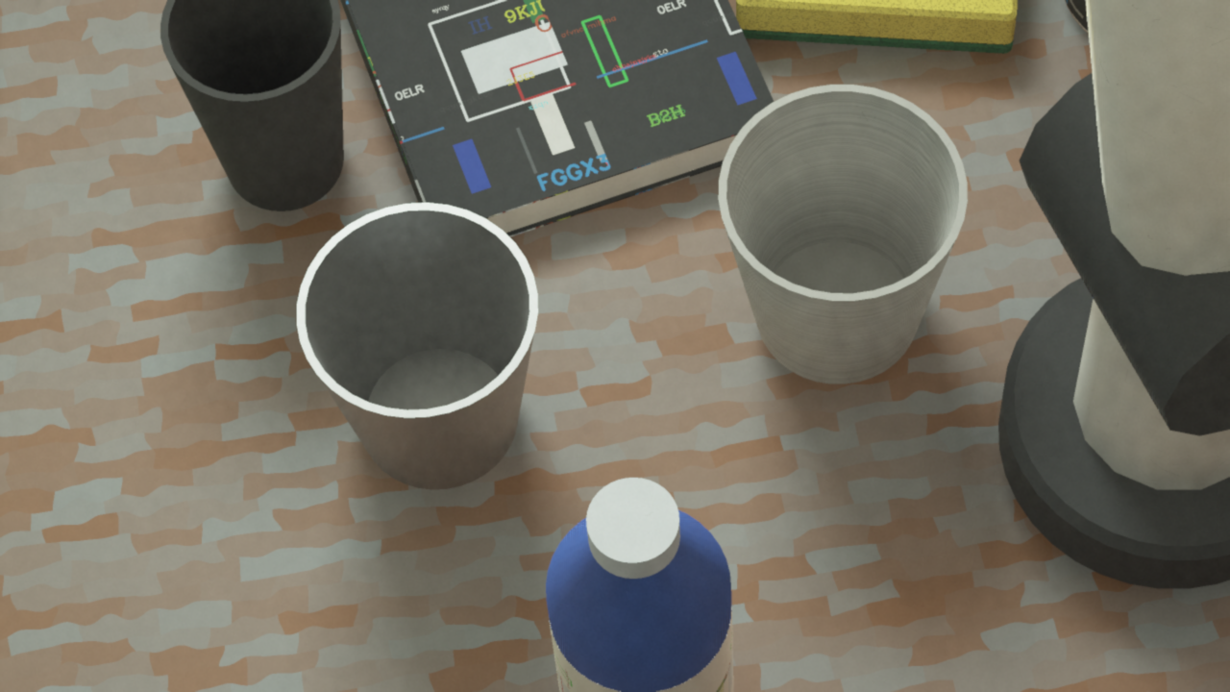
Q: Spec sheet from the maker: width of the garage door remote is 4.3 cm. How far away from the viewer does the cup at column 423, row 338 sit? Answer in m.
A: Approximately 1.29 meters.
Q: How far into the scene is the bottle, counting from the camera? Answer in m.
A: Approximately 1.081 meters.
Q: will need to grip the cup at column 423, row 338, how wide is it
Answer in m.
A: Approximately 0.086 meters.
